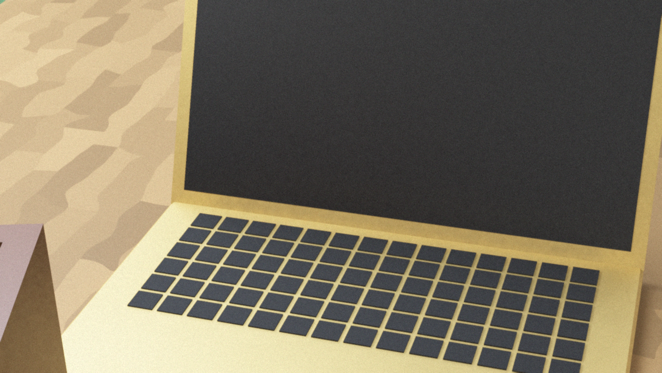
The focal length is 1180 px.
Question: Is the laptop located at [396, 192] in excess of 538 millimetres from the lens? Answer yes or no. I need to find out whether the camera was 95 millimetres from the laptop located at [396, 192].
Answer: Yes.

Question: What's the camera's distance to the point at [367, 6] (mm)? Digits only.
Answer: 752

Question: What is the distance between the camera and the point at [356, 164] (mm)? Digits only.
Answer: 766

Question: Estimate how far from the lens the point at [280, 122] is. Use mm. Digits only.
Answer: 777

